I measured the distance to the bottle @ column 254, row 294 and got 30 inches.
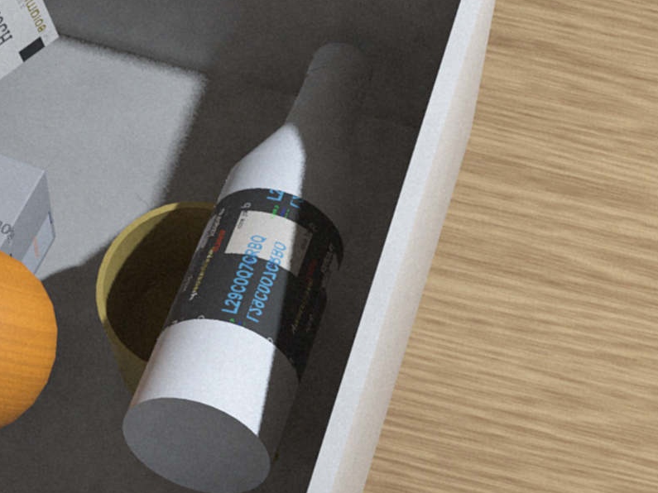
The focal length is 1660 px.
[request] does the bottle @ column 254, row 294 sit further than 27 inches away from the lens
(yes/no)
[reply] yes
